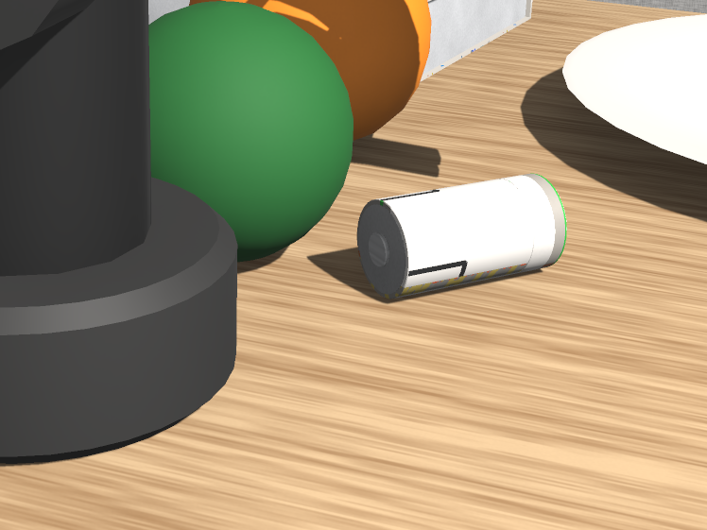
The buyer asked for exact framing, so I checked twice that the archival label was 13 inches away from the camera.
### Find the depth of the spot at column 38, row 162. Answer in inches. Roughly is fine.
Approximately 11 inches.

